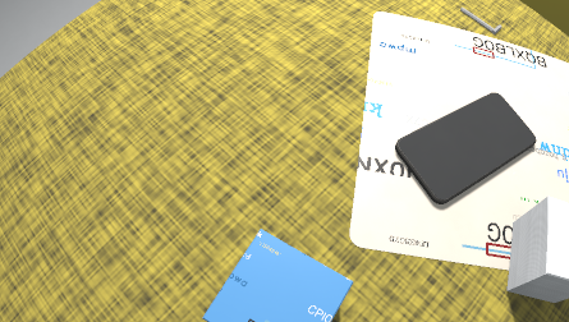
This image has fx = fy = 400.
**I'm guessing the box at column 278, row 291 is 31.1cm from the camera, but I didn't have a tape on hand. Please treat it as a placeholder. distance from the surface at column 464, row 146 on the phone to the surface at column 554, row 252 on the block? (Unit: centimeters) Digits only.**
14

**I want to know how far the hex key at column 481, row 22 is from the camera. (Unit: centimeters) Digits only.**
45.7

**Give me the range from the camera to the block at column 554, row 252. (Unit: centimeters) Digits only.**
24.7

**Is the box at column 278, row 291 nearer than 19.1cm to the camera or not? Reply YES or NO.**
NO.

